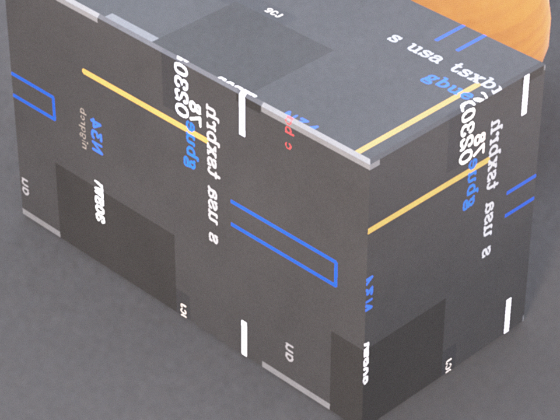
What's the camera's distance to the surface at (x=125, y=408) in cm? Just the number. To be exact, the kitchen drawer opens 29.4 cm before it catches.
52.8
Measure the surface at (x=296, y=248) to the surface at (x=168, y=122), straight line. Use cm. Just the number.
4.8
